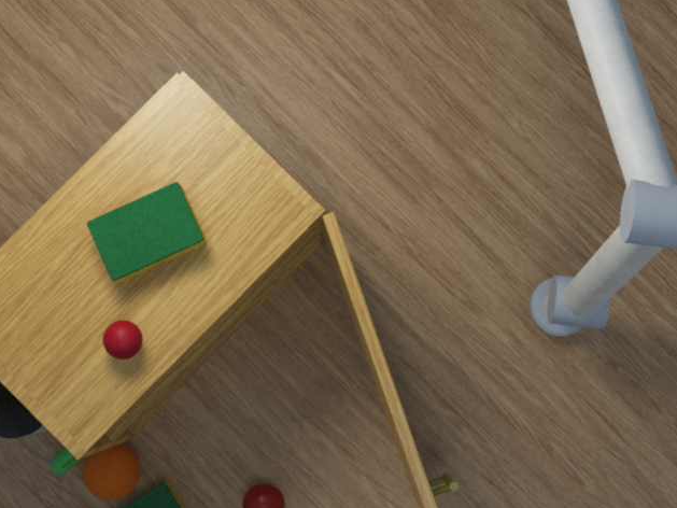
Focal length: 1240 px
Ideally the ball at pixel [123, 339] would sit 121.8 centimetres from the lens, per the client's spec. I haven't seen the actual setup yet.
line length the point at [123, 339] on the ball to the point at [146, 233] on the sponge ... 11.8 centimetres
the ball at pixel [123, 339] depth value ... 133 centimetres
